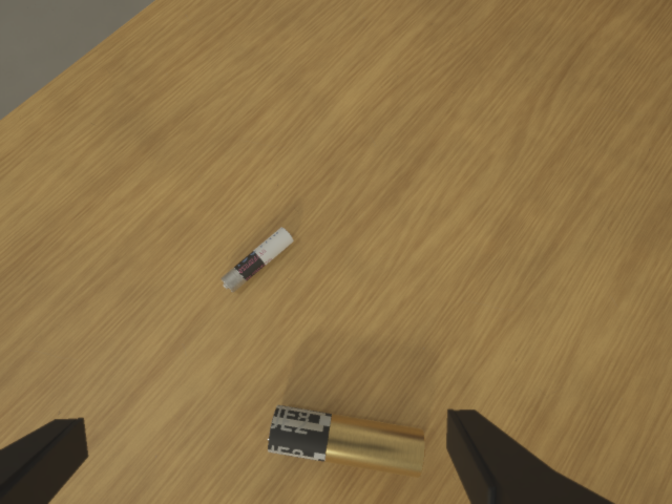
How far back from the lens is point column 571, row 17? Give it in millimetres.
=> approx. 311 mm
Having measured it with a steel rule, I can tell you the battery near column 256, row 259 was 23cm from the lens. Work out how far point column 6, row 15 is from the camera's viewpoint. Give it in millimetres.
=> approx. 1087 mm
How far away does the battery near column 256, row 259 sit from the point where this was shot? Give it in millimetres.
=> 230 mm
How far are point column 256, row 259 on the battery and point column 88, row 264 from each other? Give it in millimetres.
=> approx. 95 mm
